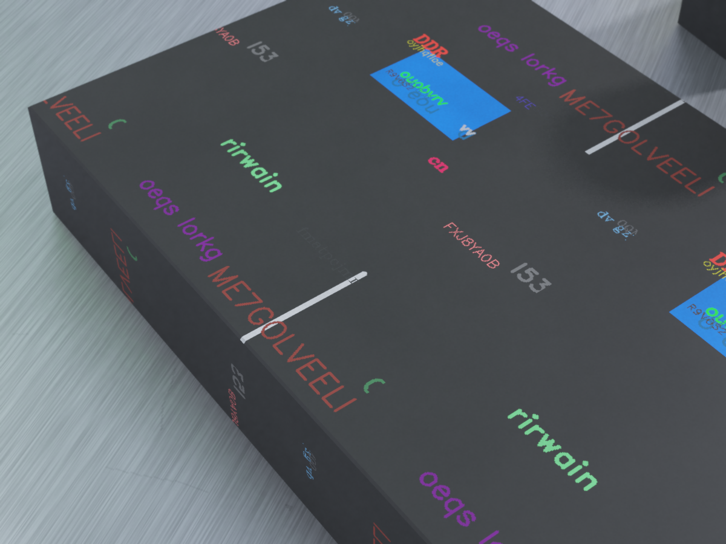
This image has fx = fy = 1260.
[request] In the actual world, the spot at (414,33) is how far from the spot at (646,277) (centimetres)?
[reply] 15.2 cm.
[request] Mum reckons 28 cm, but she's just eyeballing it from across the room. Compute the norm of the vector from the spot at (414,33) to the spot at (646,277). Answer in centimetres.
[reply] 15.2 cm.
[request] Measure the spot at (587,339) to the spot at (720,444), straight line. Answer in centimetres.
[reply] 5.1 cm.
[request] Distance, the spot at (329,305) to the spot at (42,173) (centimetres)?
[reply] 18.4 cm.
